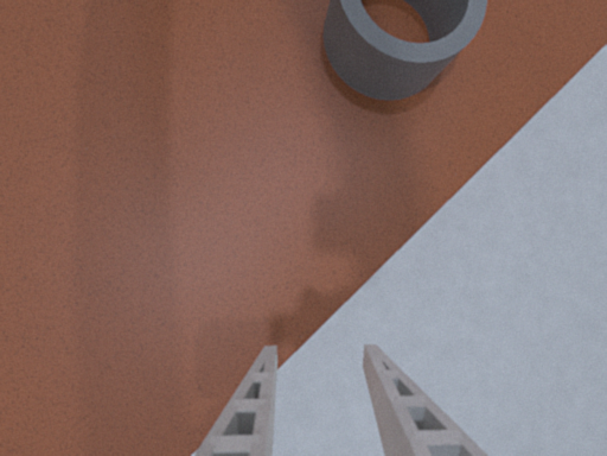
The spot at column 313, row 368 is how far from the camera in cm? About 105.5 centimeters.
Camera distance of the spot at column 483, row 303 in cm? About 114.2 centimeters.
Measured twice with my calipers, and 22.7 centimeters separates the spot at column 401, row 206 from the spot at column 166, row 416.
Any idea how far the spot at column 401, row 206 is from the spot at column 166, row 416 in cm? 22.7 centimeters.
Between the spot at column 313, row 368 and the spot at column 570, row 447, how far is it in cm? About 109.8 centimeters.
